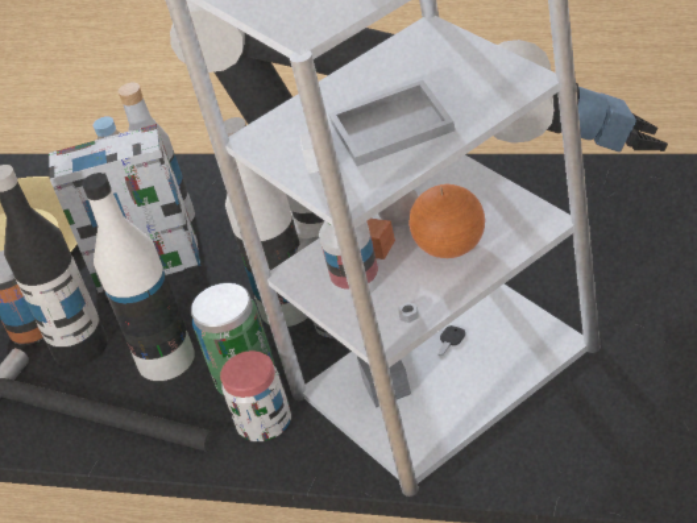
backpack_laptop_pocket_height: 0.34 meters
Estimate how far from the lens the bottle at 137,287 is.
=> The distance from the camera to the bottle at 137,287 is 1.6 meters.
